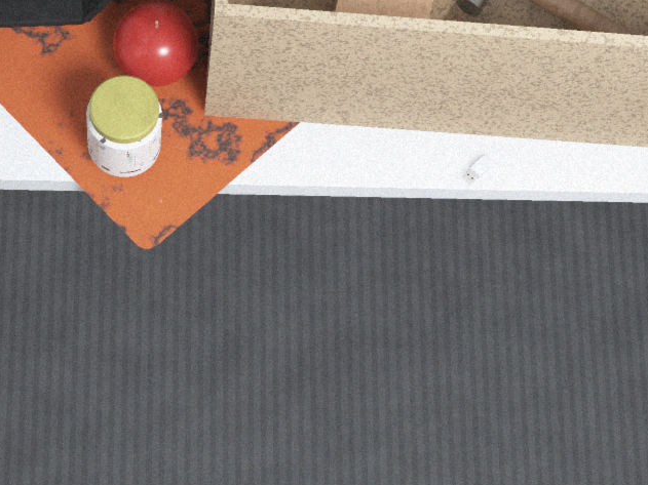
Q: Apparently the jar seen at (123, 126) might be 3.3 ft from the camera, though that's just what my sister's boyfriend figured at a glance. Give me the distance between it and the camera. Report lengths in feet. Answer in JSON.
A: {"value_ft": 5.7}
